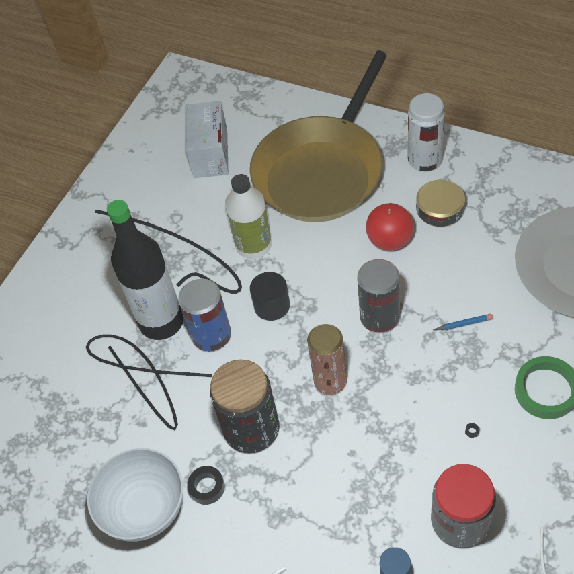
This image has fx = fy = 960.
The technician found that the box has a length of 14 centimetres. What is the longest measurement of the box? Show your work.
Real size = 14.0 cm (from the question)
No estimate is needed, so the answer is 14.0 cm.
